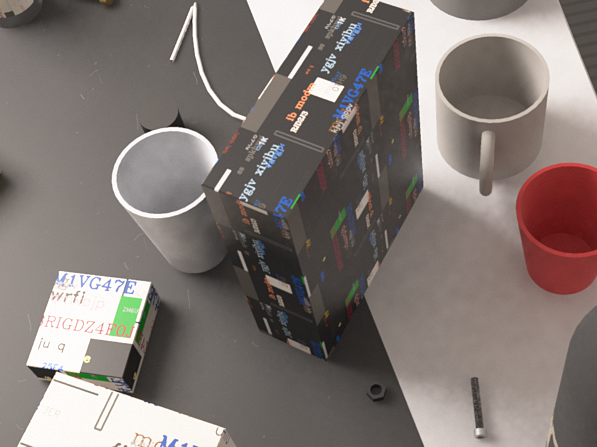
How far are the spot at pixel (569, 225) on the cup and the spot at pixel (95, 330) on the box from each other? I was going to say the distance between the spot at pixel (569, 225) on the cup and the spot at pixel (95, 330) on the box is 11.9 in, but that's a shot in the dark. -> 14.4 in
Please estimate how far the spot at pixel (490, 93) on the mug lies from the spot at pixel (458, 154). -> 3.2 in
